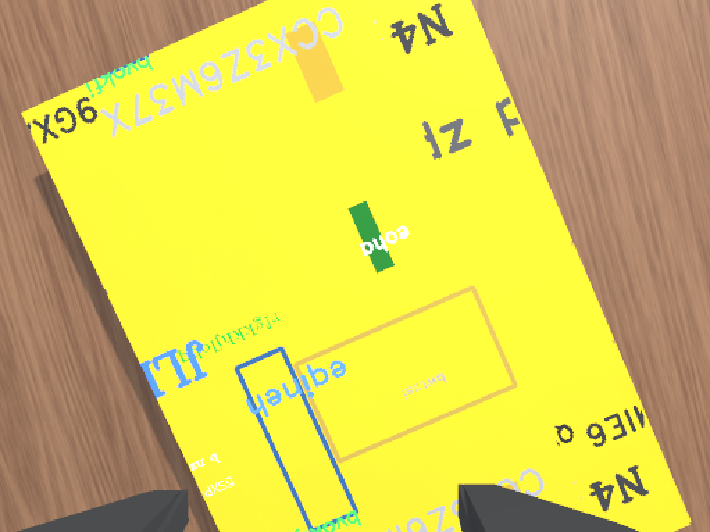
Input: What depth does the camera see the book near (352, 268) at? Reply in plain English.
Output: The z-distance from the camera to the book near (352, 268) is 197 millimetres.
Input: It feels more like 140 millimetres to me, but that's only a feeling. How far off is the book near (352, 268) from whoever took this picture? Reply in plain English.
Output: The distance from the camera to the book near (352, 268) is 197 millimetres.
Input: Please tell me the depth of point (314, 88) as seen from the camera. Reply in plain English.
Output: Point (314, 88) has a depth from the camera of 192 millimetres.
